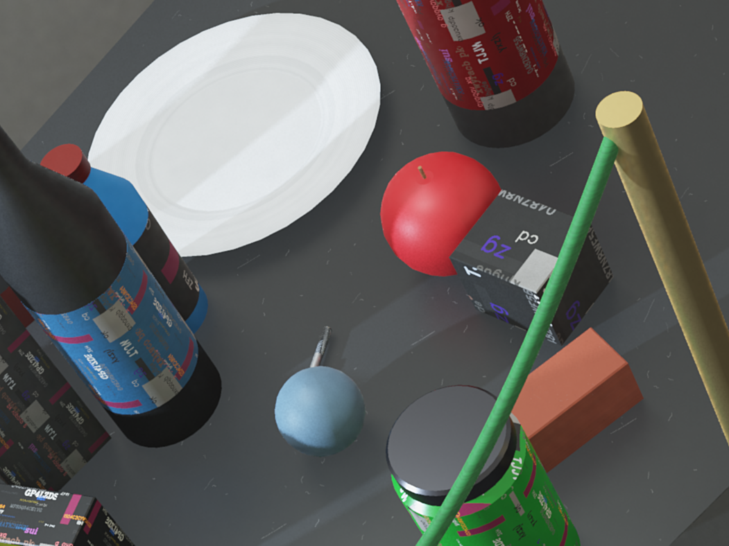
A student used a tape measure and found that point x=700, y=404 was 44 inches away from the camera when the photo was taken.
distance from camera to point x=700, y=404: 44 inches
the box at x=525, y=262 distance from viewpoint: 45.3 inches
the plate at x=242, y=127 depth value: 53.6 inches
